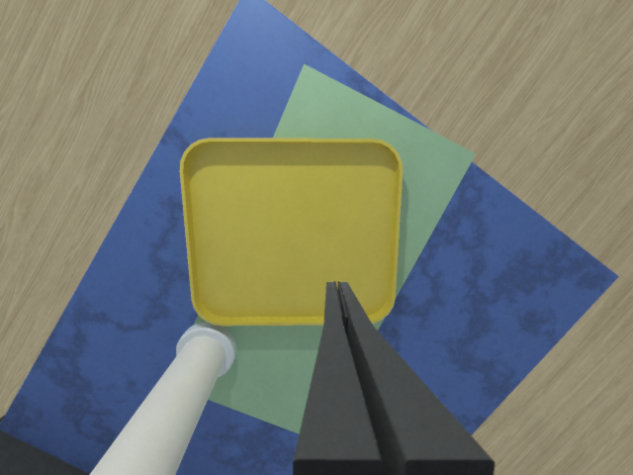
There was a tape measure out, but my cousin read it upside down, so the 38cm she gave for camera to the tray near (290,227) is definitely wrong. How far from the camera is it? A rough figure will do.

Around 44cm.

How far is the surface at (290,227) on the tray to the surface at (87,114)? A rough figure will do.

Around 128cm.

